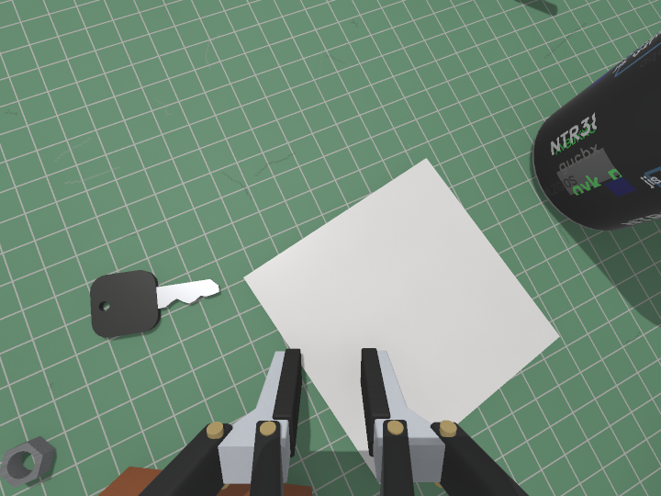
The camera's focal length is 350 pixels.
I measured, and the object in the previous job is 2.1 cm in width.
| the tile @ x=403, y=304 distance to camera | 15.1 cm |
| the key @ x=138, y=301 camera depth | 14 cm |
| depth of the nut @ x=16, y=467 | 12.6 cm |
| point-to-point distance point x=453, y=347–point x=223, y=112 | 14.7 cm |
